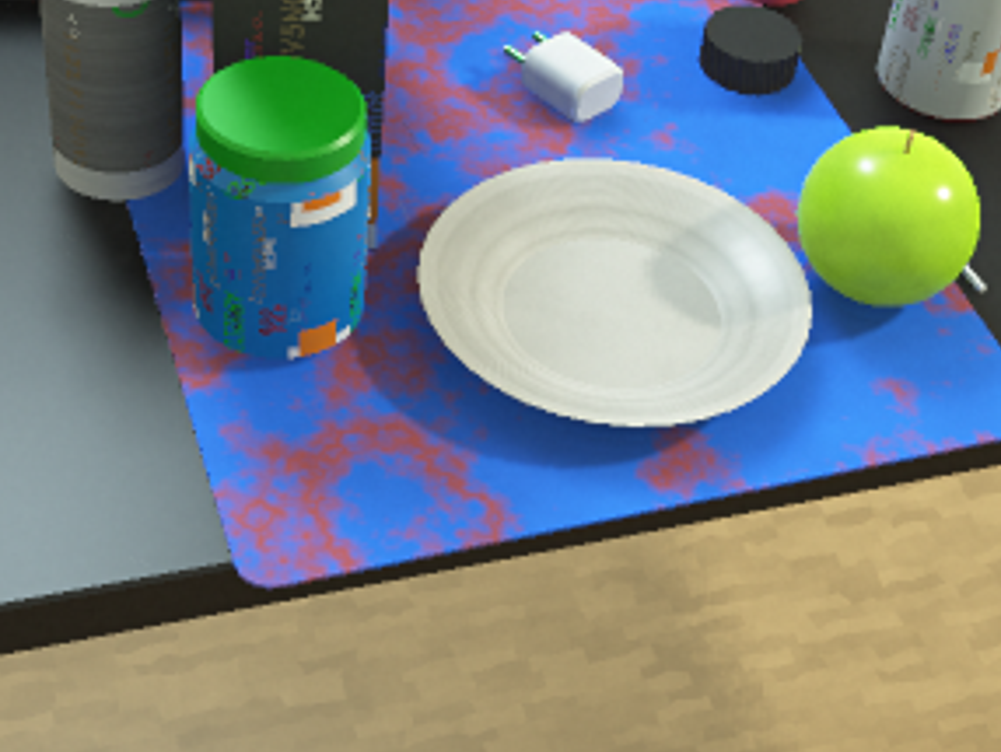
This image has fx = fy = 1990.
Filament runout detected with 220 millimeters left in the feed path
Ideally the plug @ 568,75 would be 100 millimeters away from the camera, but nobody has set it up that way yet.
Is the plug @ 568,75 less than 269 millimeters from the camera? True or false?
False
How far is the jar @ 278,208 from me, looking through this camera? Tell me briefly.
Close to 727 millimeters.
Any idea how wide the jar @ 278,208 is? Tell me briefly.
Close to 65 millimeters.
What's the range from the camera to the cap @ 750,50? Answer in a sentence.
I'd estimate 954 millimeters.
